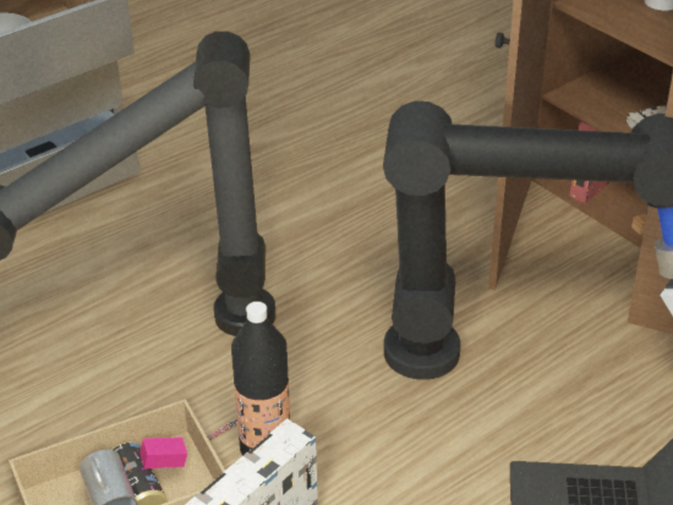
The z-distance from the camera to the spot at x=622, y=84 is 2.6 meters.
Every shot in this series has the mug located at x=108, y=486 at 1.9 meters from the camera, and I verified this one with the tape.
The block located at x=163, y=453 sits 1.99 meters from the camera.
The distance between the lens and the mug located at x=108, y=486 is 1.9 meters.
